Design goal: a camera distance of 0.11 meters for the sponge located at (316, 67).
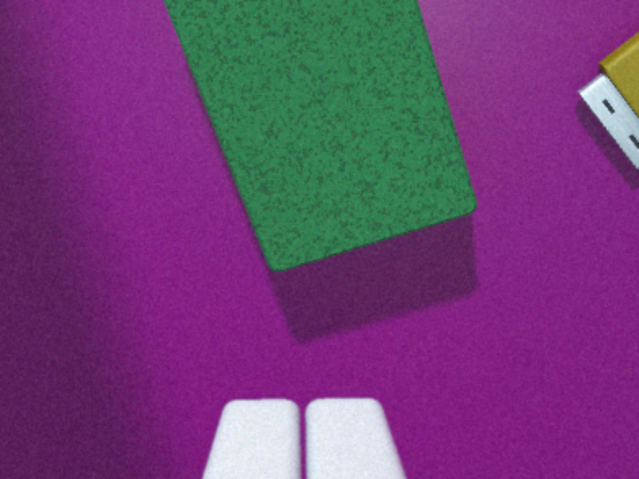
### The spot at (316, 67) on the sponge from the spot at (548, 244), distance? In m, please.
0.1

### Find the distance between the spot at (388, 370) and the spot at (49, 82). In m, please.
0.14

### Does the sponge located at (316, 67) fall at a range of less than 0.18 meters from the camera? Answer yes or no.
No

